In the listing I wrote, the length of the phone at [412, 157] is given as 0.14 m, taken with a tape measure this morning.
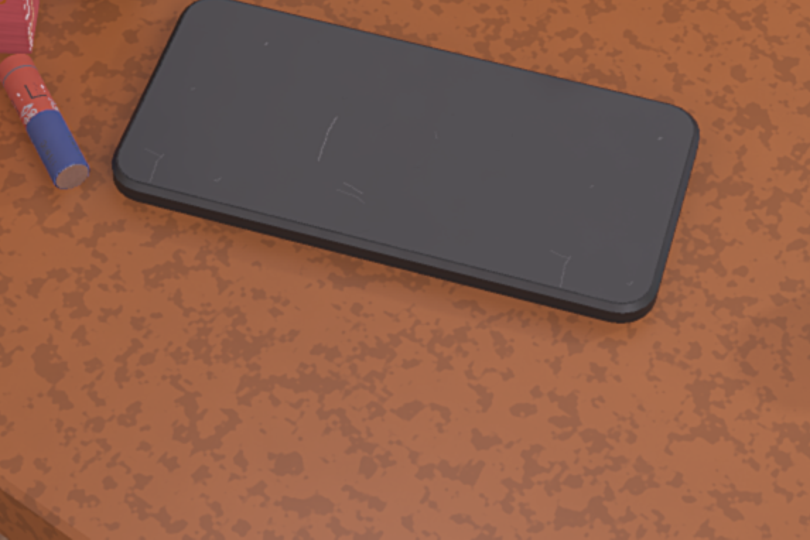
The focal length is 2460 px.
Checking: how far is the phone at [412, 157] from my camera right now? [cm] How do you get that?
True span ≈ 14.0 cm (from the question)
Endpoints: (146, 87), (676, 222)
Span in pixels = sqrt((676 - 146)^2 + (222 - 87)^2) = 547 px
Depth = focal length * true span / span in pixels = 2460 * 14.0 / 547 = 63.0 cm
